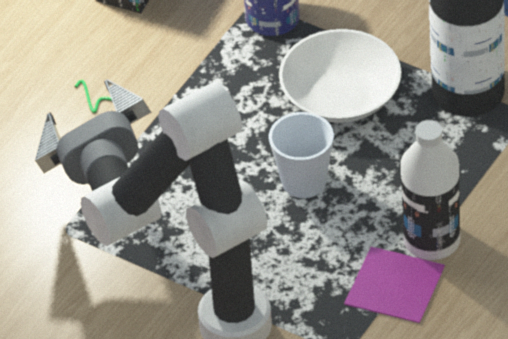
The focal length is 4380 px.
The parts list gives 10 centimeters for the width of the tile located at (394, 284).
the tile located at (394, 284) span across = 10 centimeters.
